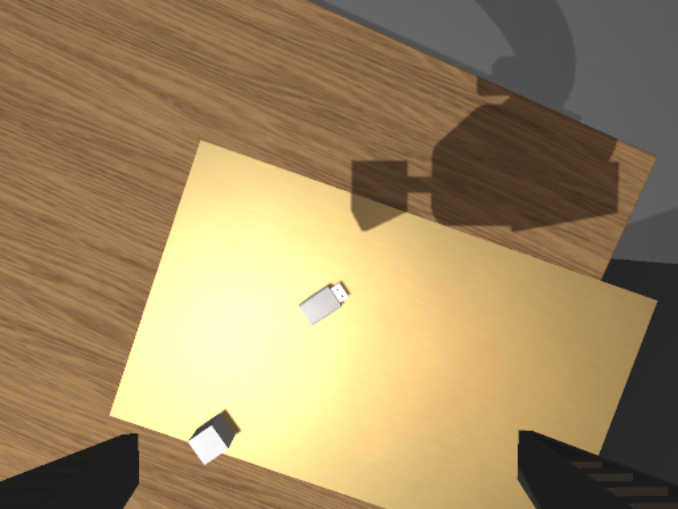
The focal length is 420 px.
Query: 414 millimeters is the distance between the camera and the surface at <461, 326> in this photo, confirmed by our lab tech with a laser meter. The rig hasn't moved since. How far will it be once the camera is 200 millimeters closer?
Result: 214 millimeters
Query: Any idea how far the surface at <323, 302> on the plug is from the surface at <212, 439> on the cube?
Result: 163 millimeters
